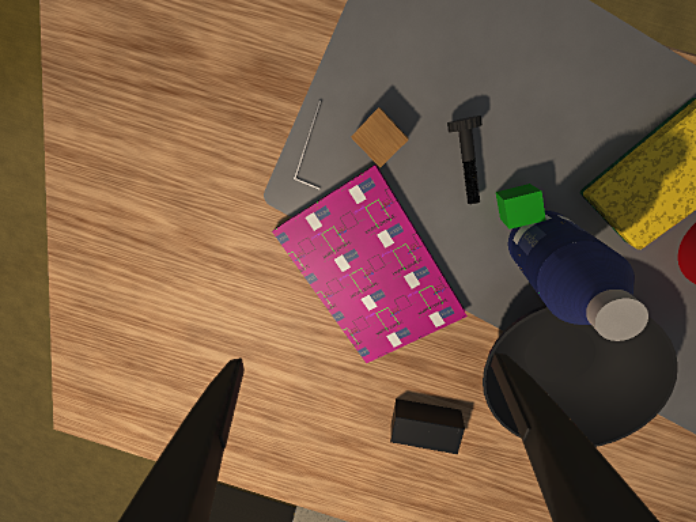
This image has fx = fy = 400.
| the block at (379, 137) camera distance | 14 inches. |
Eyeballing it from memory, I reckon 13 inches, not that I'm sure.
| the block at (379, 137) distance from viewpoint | 14 inches. |
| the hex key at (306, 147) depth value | 15 inches. |
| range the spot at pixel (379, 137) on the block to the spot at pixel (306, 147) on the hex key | 3 inches. |
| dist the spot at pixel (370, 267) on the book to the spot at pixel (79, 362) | 16 inches. |
